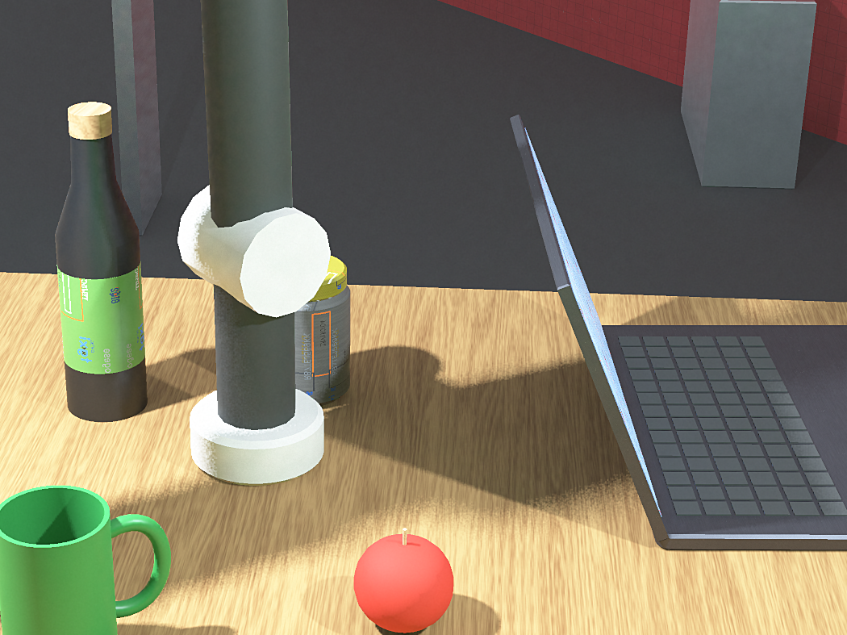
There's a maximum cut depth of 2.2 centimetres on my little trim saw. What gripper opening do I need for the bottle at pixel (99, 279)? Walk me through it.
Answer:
Distance from the camera ≈ 125.1 cm
Opposite edges: (57, 264), (139, 259)
Span in pixels = √((139 − 57)² + (264 − 259)²) = 82 px
Focal length ≈ 1760 px
Actual span = distance from the camera × span in pixels / focal length = 125.1 × 82 / 1760 = 5.8 cm
